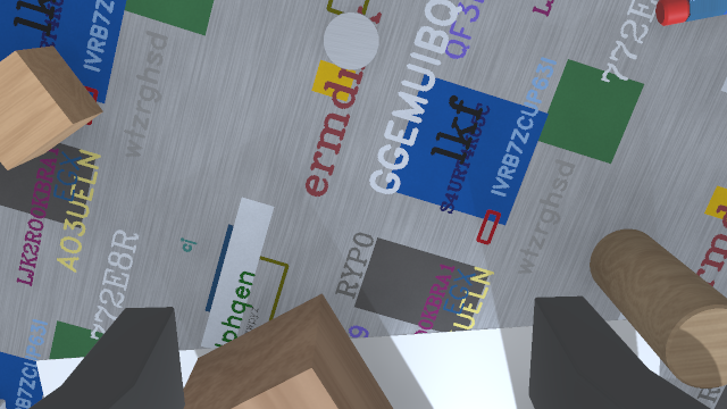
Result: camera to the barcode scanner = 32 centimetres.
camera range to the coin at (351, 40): 25.6 centimetres
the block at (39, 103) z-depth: 23.5 centimetres
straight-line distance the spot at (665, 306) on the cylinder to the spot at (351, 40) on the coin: 14 centimetres
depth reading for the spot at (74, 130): 25.9 centimetres
